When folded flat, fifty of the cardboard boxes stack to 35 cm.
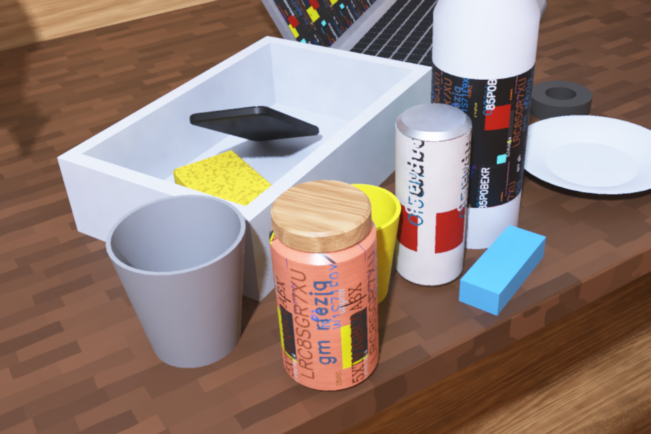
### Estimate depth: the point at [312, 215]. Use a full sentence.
In camera coordinates, the point at [312, 215] has a depth of 45.3 cm.

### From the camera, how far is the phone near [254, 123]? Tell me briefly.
The camera depth at the phone near [254, 123] is 68.3 cm.

